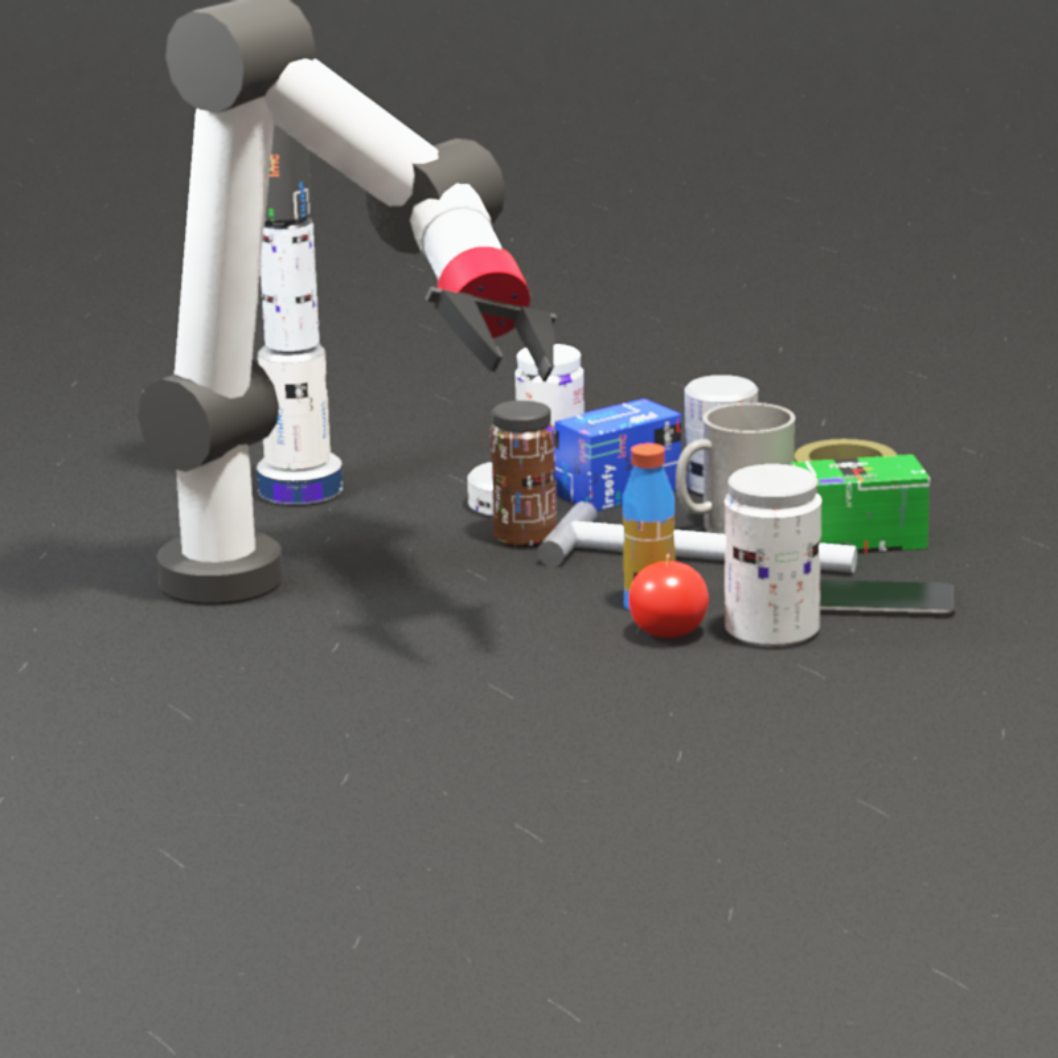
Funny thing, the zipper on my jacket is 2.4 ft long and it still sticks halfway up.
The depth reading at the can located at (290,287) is 9 ft.
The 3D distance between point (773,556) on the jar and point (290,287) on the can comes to 2 ft.
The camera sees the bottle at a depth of 9 ft.
